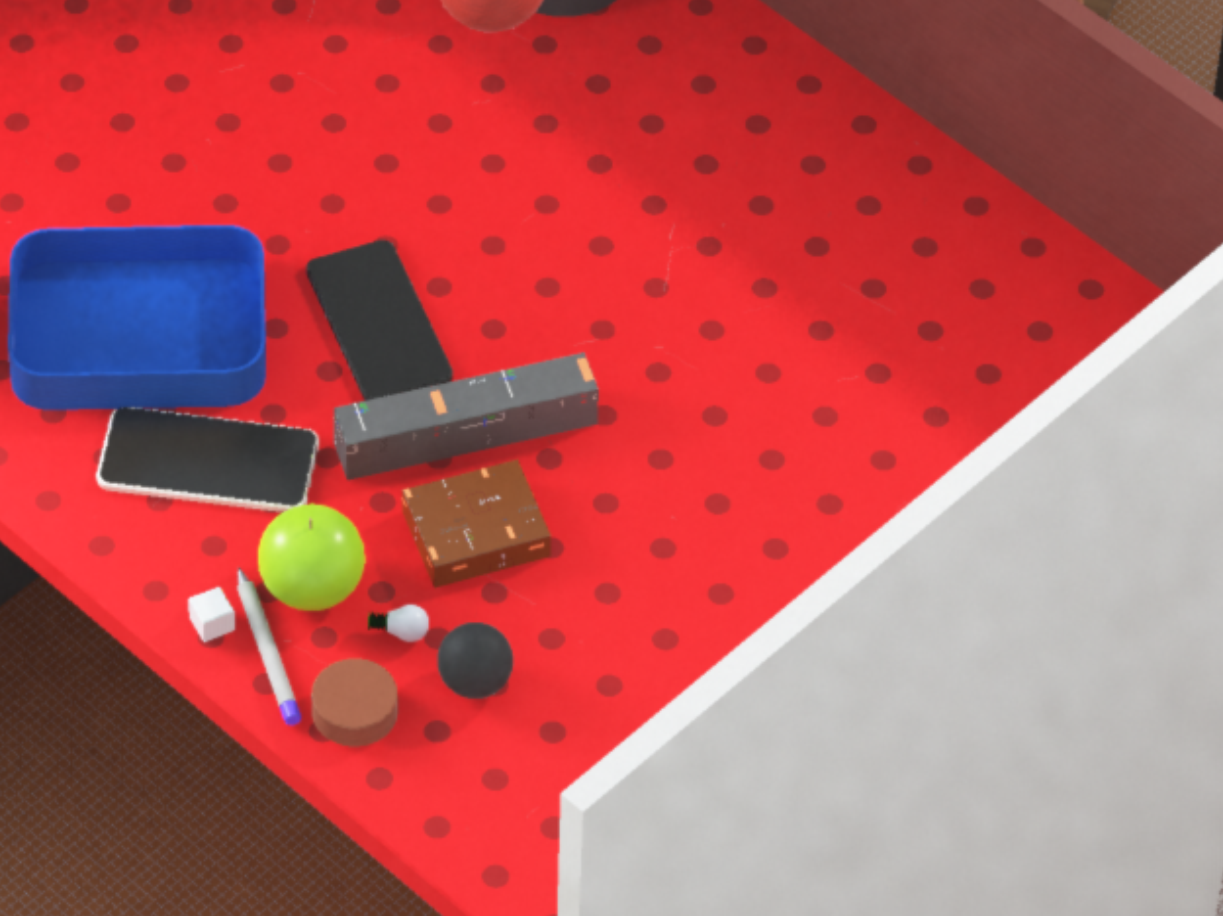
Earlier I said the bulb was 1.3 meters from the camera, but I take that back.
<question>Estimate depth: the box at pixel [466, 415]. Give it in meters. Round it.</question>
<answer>Around 4.4 meters</answer>
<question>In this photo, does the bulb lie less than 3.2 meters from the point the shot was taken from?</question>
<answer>No</answer>
